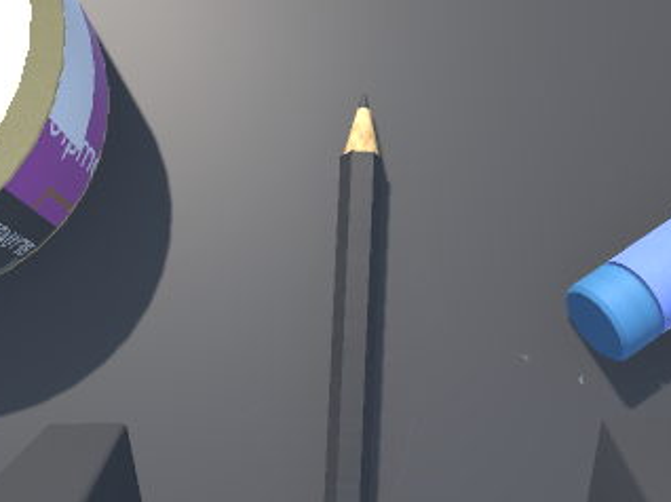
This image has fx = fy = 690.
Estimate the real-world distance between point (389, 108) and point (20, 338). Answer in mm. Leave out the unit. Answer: 94
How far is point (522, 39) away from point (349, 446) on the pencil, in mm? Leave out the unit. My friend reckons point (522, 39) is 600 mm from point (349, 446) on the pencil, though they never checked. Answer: 102
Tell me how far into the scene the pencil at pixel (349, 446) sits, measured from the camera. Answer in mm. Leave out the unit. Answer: 136
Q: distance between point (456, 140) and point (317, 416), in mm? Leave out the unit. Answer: 70
